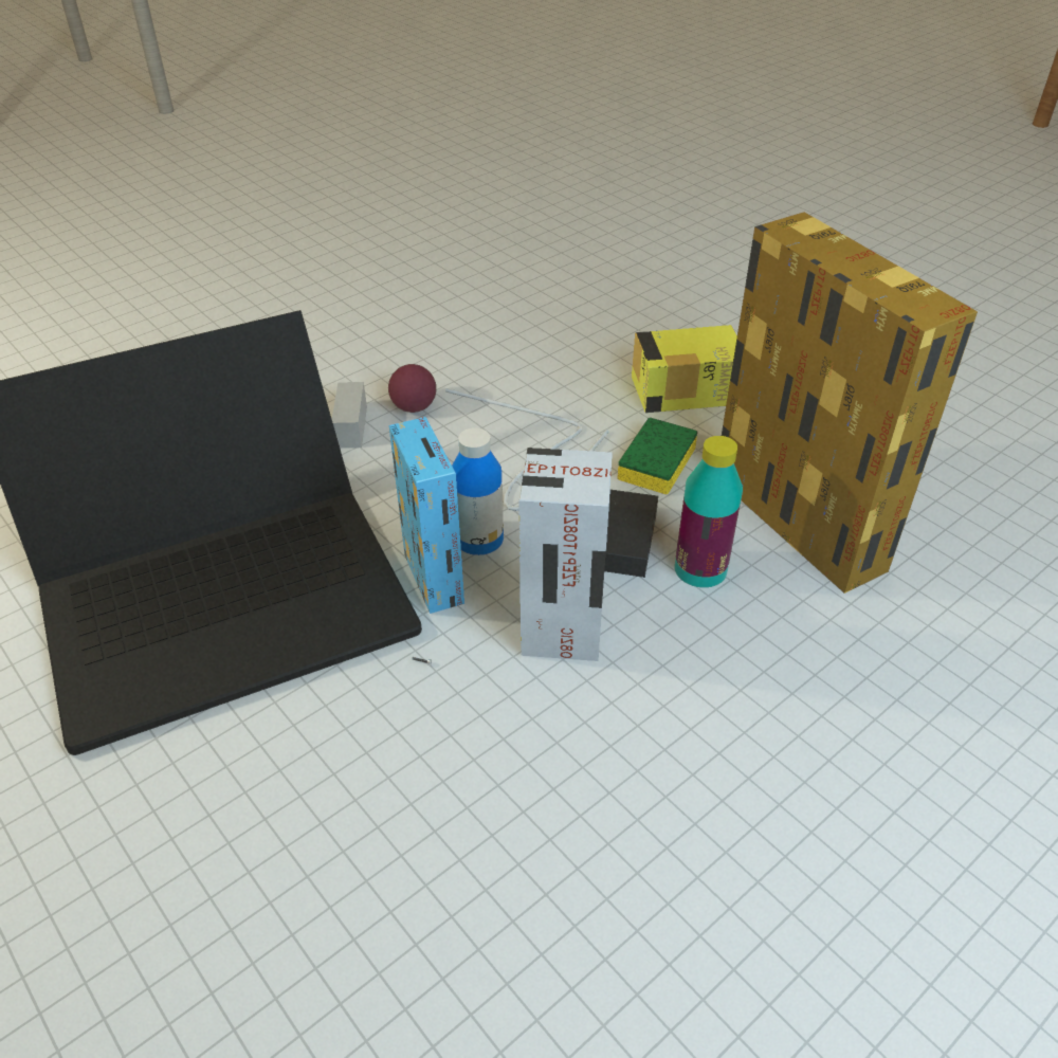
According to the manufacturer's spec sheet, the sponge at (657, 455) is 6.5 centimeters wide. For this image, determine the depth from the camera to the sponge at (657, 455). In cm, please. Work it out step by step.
Real size = 6.5 cm (from the question)
Opposite edges: (629, 446), (685, 464)
Size in the image = sqrt((685 - 629)^2 + (464 - 446)^2) = 59 px
Focal length: about 1010 px
Depth = focal length * real size / size in the image = 1010 * 6.5 / 59 = 111.3 cm
